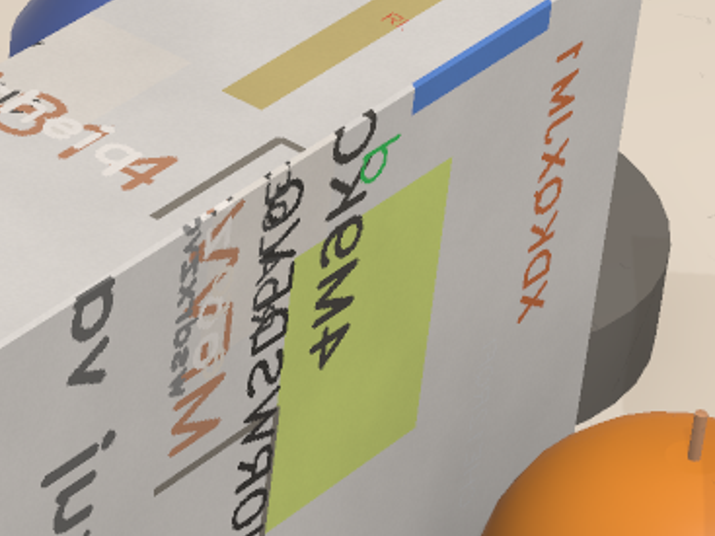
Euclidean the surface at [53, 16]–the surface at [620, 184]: 7.2 inches.
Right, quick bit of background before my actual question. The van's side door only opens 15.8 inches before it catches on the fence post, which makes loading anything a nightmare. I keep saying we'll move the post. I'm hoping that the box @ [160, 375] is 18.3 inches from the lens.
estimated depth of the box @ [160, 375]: 34.8 inches.
